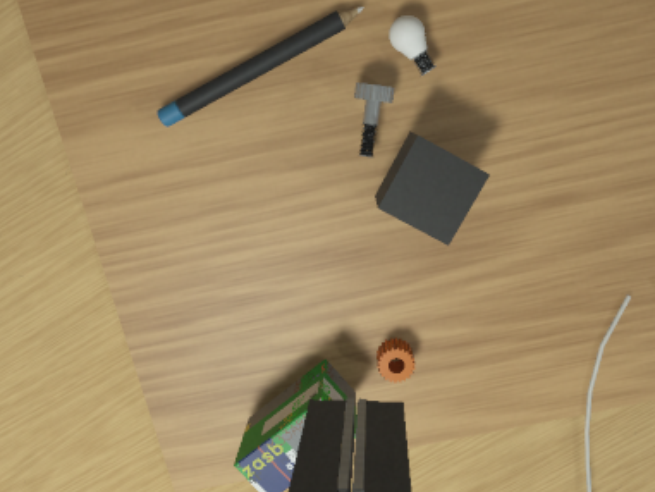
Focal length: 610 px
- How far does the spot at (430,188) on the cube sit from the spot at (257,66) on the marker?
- 12.9 centimeters.
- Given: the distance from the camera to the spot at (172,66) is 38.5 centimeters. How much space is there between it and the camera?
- 38.5 centimeters.
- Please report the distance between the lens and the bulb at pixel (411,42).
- 35.7 centimeters.
